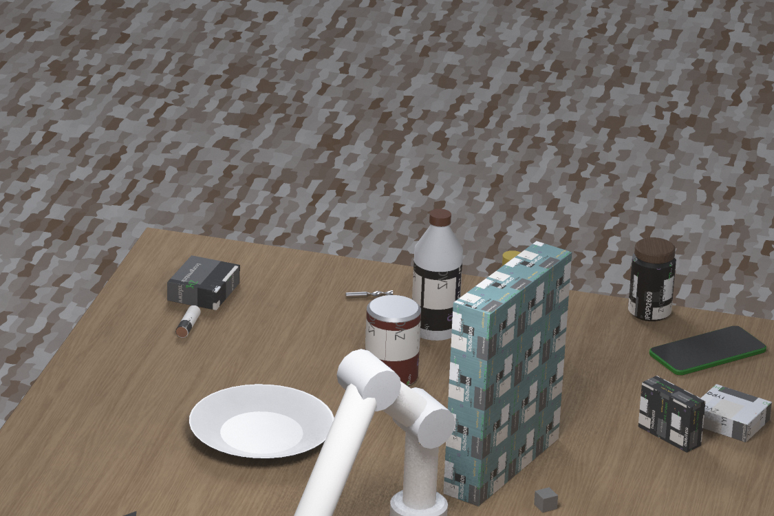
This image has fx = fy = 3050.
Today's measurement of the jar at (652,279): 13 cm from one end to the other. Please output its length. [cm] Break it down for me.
Real size = 13.0 cm (as stated)
Answer: 13.0 cm
